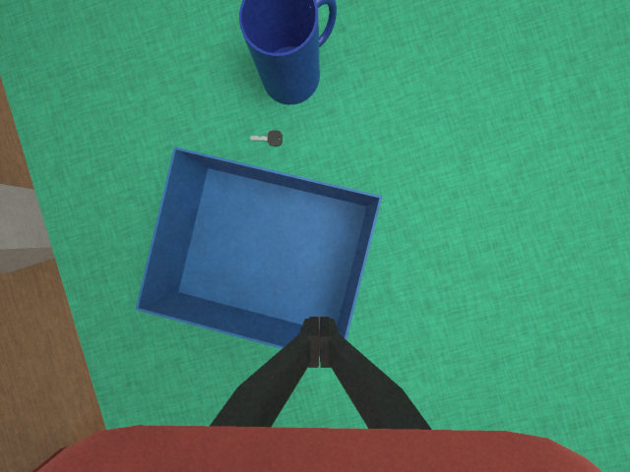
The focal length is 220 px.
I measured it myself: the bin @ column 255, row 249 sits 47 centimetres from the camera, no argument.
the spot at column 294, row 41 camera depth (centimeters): 45
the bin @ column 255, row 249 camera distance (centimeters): 47
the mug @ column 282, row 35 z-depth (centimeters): 44
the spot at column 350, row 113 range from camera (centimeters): 47
